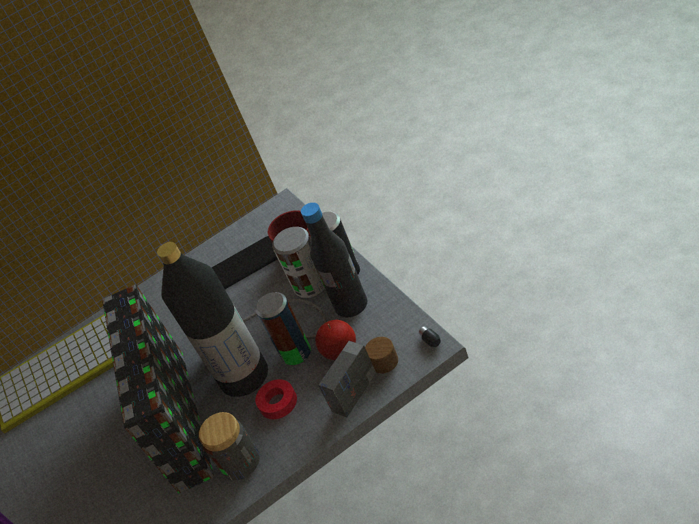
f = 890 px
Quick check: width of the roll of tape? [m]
0.06
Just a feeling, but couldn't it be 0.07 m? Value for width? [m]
0.06
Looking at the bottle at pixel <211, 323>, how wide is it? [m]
0.09
